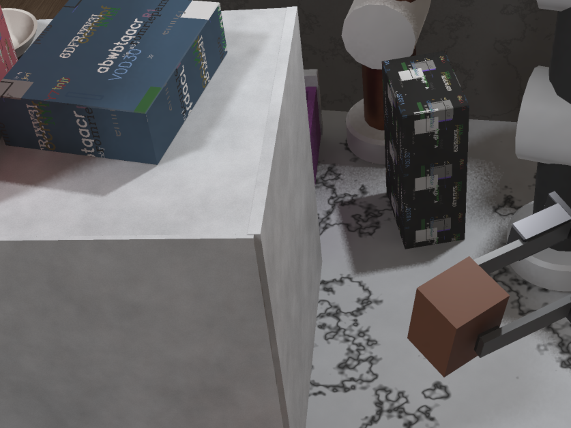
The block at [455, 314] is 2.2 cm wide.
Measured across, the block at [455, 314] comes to 2.2 cm.
